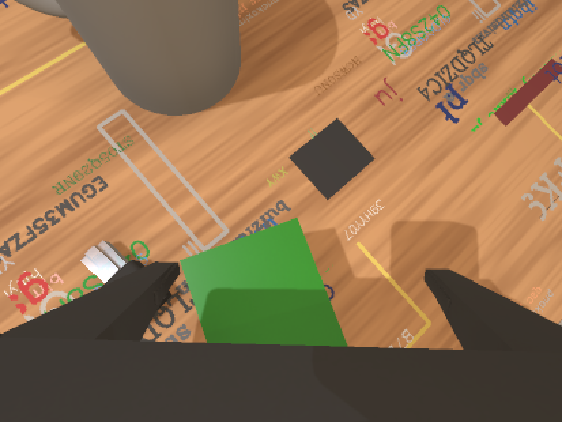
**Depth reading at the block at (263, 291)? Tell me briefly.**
Around 10.2 centimeters.

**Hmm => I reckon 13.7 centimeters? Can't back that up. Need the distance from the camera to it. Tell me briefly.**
Depth: 10.2 centimeters.

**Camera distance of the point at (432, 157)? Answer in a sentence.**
It's about 17.4 centimeters away.

